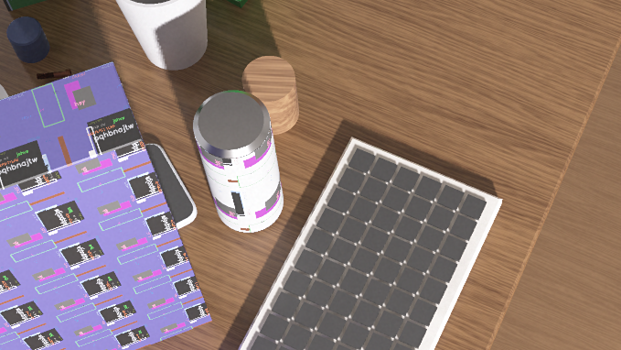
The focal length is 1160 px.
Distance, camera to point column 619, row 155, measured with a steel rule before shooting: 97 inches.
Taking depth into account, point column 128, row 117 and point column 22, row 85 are 20 inches apart.
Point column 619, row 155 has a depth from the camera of 97 inches.
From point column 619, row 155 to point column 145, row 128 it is 58 inches.
